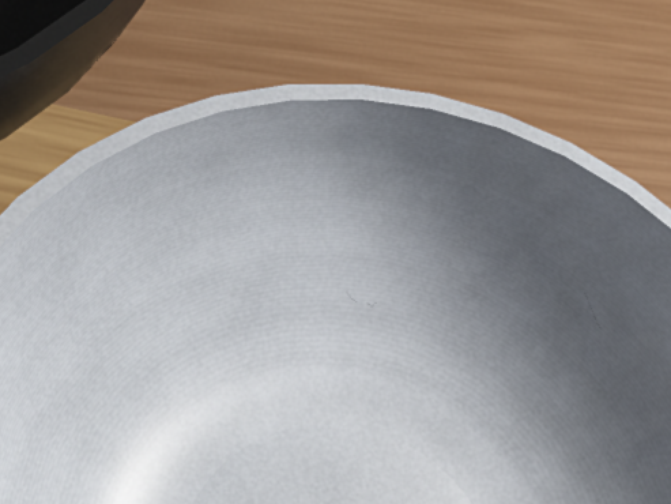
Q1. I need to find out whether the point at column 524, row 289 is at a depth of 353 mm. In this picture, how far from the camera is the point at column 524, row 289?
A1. 218 mm

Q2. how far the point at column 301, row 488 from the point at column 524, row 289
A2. 50 mm

